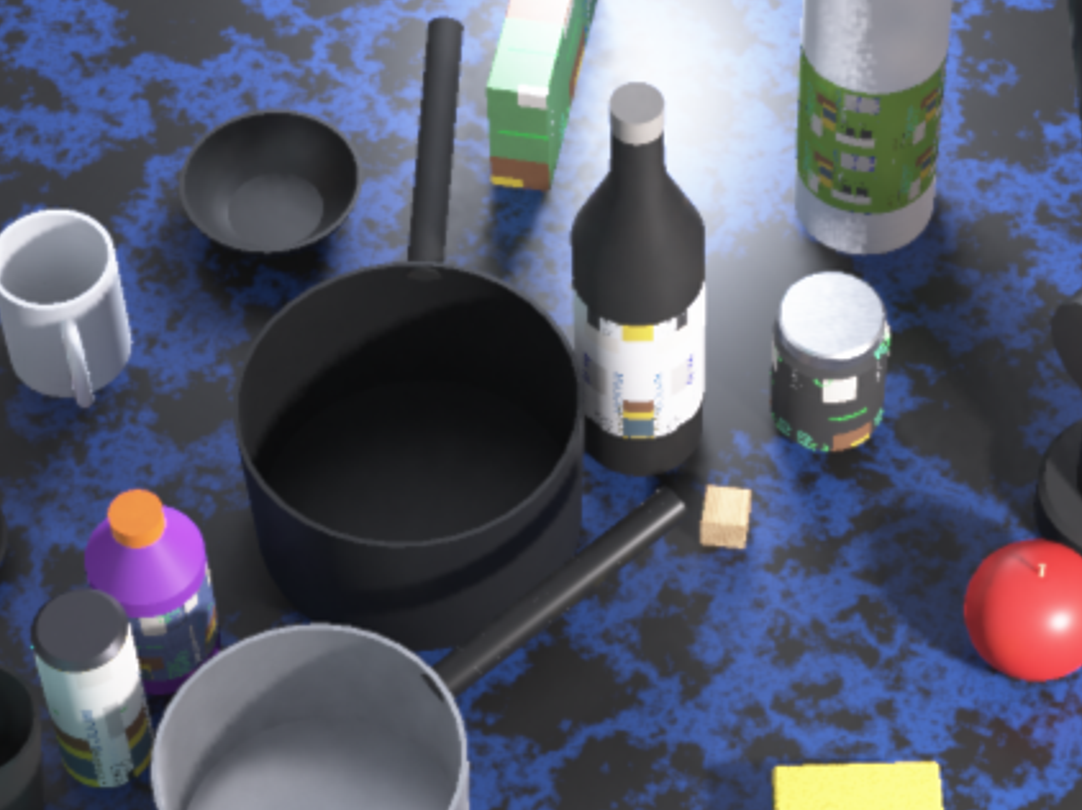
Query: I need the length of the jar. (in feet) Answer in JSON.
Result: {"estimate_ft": 0.4}
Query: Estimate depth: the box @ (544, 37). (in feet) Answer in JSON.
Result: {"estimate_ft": 7.4}
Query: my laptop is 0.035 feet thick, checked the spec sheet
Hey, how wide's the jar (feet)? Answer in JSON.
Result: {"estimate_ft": 0.2}
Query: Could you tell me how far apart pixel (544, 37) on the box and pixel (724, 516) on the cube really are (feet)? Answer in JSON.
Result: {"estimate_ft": 1.1}
